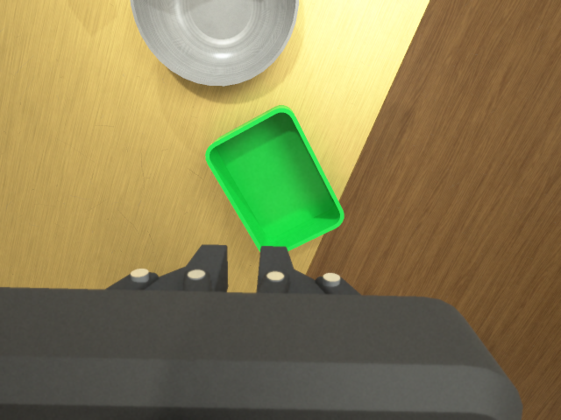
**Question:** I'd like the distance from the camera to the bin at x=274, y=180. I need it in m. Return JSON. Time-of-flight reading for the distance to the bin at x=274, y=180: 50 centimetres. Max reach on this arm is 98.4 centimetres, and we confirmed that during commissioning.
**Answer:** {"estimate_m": 0.5}

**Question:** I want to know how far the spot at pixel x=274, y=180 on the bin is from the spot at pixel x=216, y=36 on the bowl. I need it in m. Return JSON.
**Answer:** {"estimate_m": 0.18}

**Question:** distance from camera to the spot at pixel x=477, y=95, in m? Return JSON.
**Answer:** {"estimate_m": 1.263}

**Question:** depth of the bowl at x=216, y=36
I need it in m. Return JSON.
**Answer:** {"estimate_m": 0.448}

